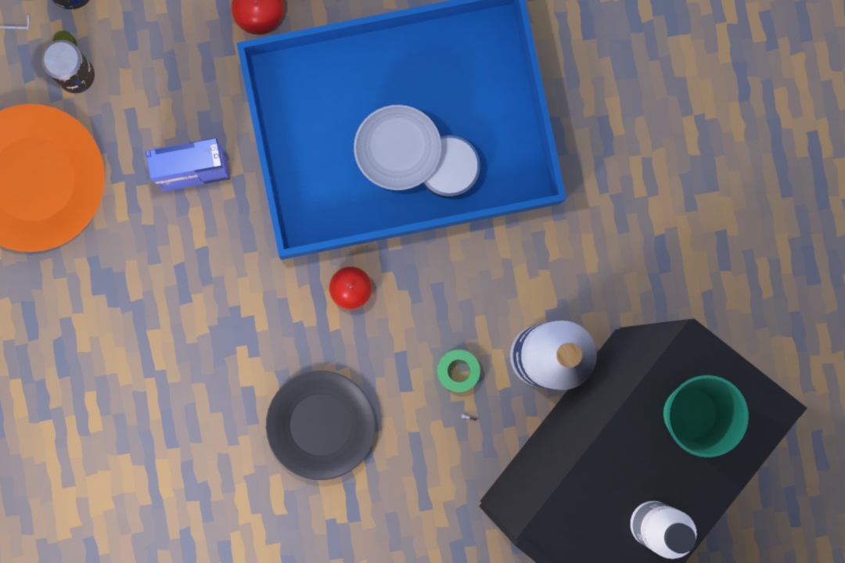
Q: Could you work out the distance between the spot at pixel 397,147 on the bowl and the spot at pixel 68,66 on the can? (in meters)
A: 0.46
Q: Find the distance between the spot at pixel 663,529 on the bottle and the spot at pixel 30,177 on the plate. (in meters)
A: 1.1
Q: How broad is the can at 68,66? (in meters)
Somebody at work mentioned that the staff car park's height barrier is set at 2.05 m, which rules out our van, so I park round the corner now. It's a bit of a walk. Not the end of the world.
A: 0.05
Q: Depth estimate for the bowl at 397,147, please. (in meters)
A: 2.42
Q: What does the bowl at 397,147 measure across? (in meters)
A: 0.12
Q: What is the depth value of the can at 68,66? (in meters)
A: 2.33
